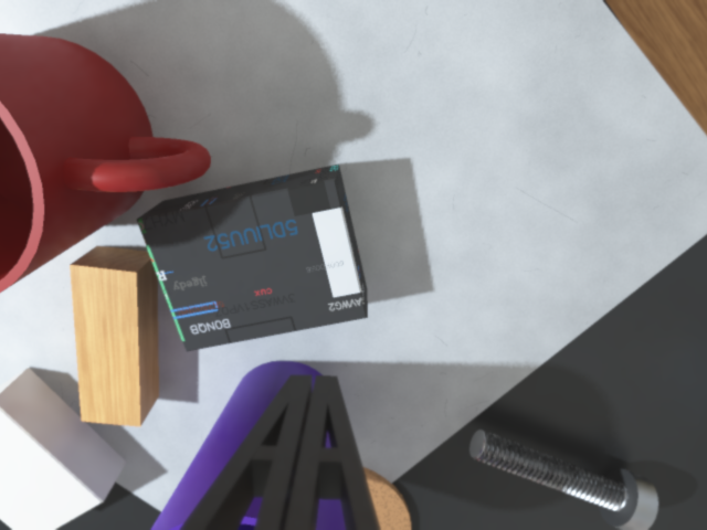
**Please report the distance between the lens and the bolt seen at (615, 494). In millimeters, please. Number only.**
280

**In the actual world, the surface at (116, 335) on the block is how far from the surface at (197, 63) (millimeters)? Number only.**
125

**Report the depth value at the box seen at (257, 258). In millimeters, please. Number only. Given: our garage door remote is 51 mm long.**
221

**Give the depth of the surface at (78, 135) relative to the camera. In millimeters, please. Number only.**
177

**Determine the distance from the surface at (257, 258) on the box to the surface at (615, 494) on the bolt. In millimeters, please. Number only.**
227

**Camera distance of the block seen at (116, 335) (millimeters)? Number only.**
244

